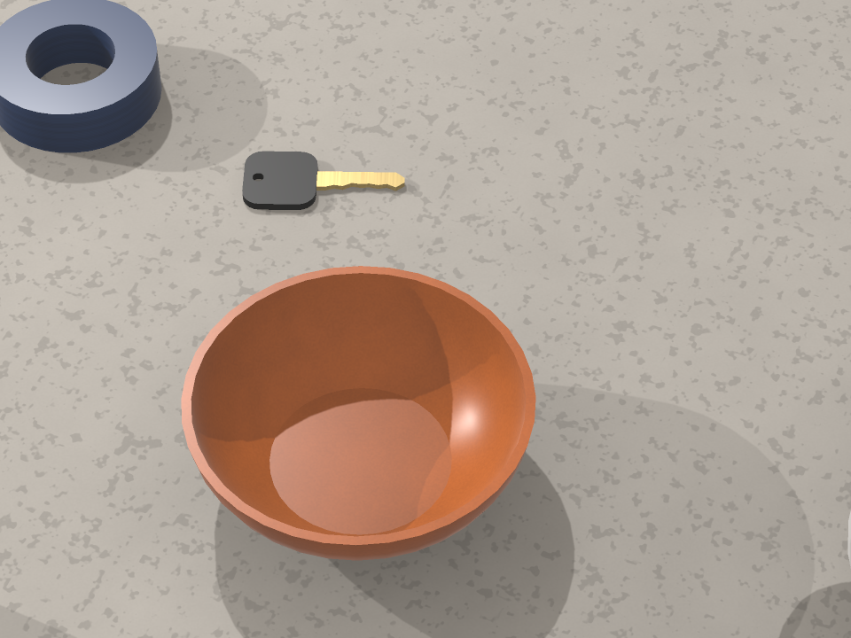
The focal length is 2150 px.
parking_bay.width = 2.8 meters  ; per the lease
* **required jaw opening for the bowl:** 0.106 meters
